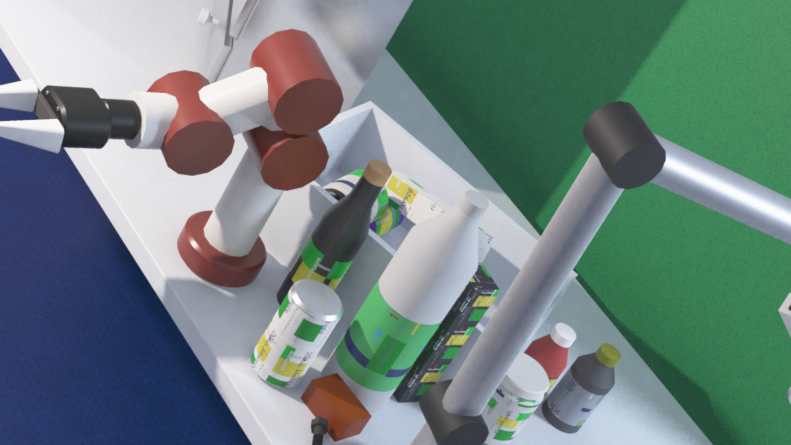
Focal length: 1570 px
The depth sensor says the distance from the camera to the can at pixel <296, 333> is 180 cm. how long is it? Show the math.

Distance = 180.0 cm (as stated)
Edges: (267, 382), (326, 285)
Size in pixels = √((326 - 267)² + (382 - 285)²) = 114 px
Real size = distance · size in pixels / focal length = 180.0 · 114 / 1570 = 13.1 cm
